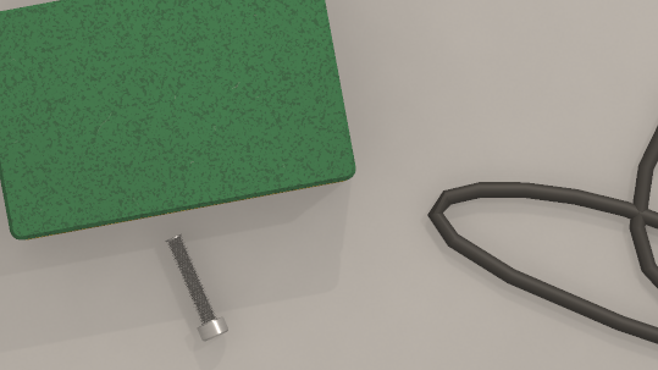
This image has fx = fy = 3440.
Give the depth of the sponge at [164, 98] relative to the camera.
0.899 m
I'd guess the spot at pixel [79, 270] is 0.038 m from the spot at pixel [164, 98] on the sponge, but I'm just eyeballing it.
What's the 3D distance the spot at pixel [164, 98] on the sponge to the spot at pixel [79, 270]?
0.056 m
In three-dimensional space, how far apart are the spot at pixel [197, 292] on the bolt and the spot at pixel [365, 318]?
0.046 m
